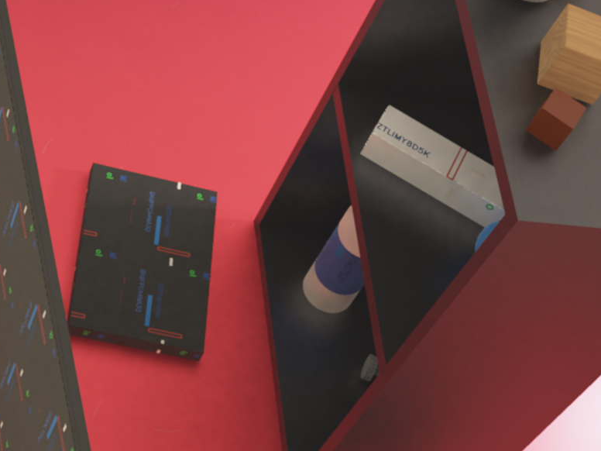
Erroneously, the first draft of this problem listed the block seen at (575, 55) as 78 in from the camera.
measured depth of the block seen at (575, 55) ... 46 in
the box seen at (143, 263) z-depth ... 64 in
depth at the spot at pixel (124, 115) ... 69 in
